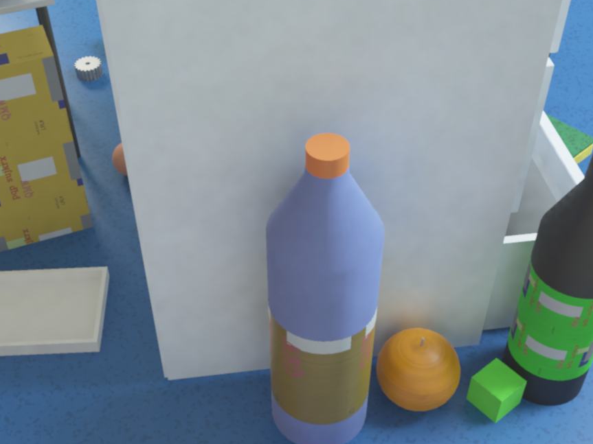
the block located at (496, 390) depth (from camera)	0.76 meters
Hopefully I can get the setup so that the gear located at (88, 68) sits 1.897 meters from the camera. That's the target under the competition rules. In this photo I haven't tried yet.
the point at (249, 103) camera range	0.599 meters
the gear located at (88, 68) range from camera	1.169 meters
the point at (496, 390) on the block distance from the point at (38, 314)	0.463 meters
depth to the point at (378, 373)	0.766 meters
